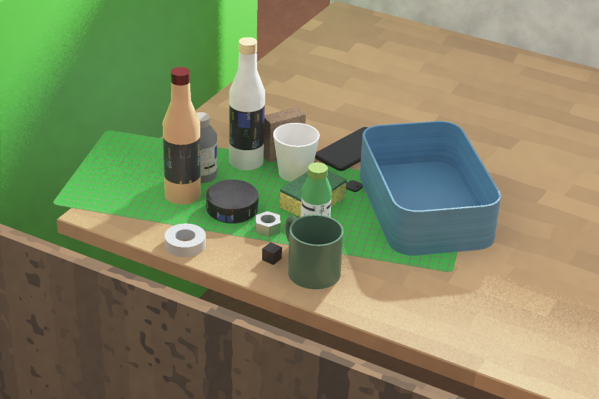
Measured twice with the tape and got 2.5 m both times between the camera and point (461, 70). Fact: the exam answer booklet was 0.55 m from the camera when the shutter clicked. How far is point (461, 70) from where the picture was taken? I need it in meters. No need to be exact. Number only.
2.5
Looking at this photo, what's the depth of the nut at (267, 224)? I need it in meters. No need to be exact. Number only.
2
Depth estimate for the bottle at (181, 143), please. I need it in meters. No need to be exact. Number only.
2
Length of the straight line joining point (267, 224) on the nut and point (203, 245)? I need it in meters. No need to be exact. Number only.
0.1
